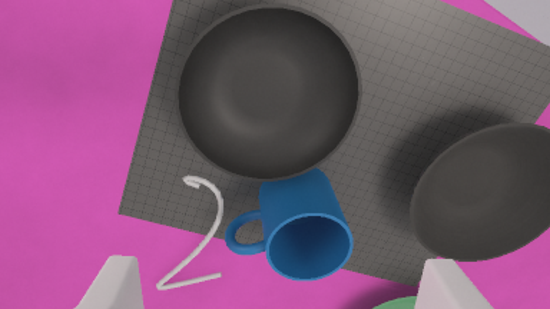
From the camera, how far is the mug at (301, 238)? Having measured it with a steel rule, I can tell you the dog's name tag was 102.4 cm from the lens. 41.4 cm
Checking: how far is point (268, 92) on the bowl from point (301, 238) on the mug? 15.3 cm
